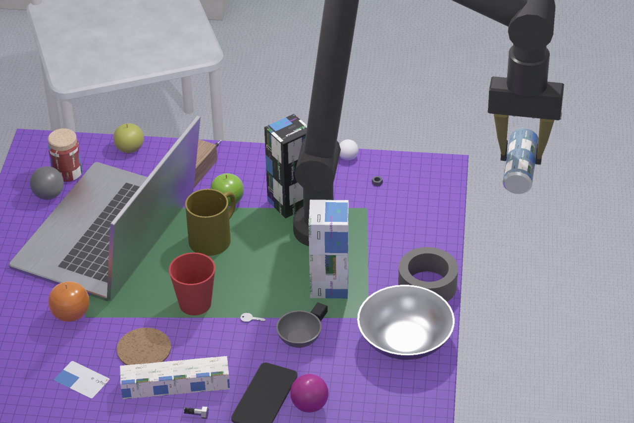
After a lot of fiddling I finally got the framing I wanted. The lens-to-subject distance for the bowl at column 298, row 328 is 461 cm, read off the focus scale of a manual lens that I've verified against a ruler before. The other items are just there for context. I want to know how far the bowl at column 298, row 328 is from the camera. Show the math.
Depth = 461.0 cm (your figure)
Answer: 461.0 cm
